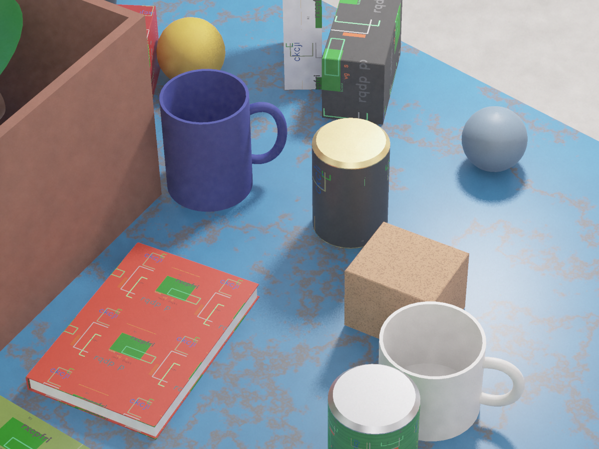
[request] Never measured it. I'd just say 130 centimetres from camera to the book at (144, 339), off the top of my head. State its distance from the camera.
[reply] 147 centimetres
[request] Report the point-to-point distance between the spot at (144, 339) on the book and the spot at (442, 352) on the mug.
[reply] 27 centimetres
